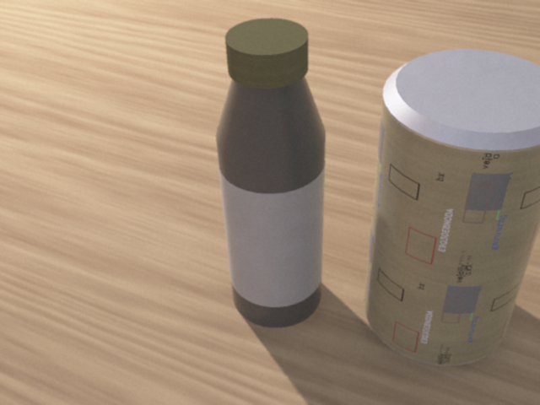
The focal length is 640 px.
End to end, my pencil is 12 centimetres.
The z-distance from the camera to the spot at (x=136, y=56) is 52 centimetres.
